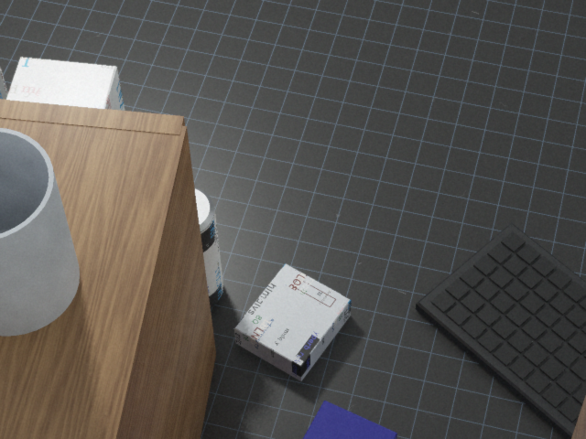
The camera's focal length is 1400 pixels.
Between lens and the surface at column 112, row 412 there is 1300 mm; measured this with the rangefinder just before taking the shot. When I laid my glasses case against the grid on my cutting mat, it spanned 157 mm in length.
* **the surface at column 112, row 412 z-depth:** 1300 mm
